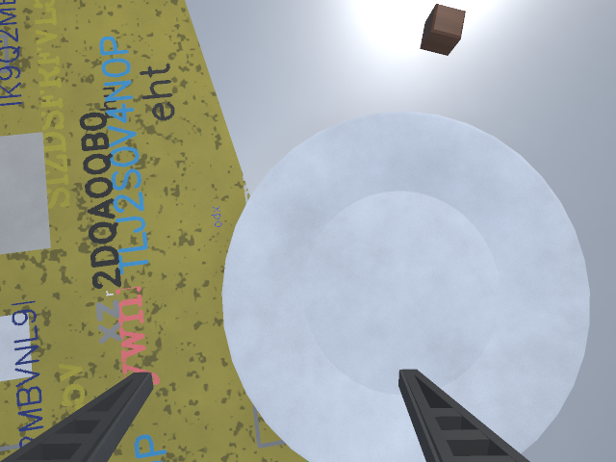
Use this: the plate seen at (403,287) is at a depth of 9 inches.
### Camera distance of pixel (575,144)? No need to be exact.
Around 10 inches

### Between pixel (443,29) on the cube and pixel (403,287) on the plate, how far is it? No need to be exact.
Around 7 inches

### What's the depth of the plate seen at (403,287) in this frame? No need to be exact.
9 inches

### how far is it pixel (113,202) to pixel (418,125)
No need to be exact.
Around 8 inches

